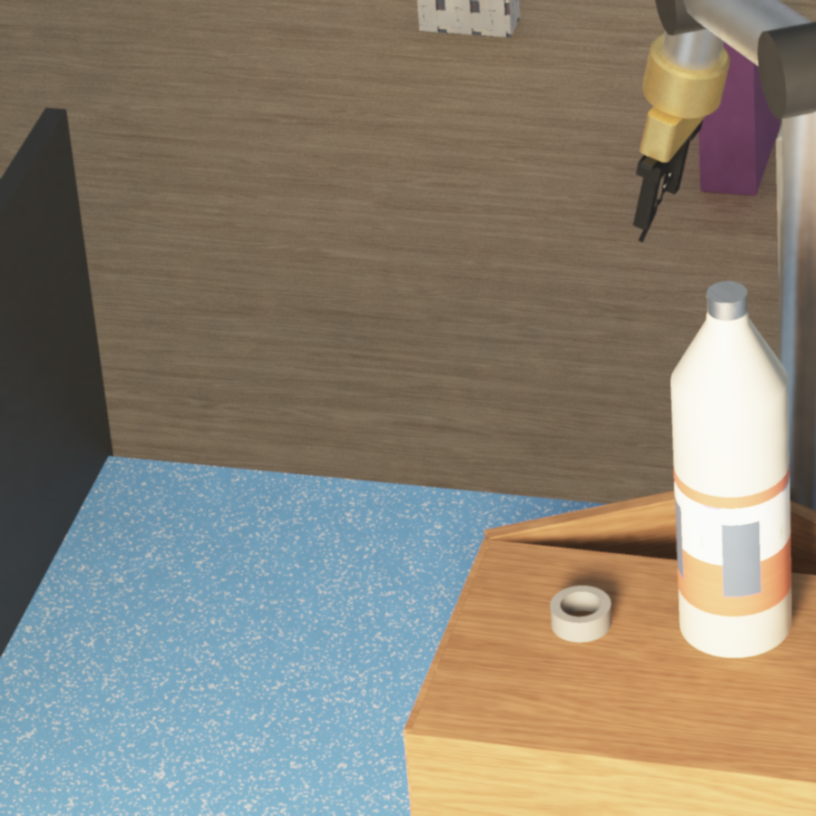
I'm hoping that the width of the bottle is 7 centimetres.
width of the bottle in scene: 9 centimetres
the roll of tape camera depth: 311 centimetres
